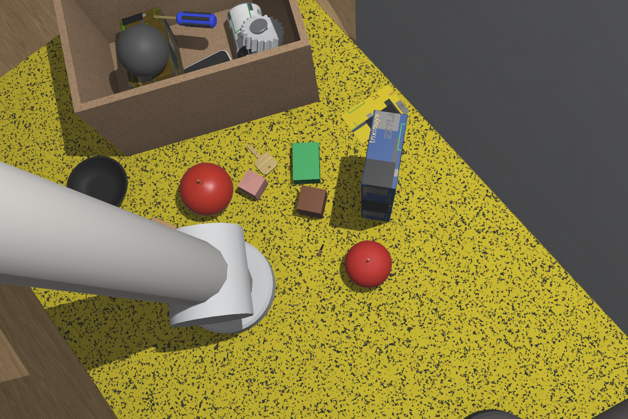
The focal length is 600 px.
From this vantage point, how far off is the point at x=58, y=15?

Depth: 30.3 inches.

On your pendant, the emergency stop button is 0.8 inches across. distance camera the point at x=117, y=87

About 36.3 inches from the camera.

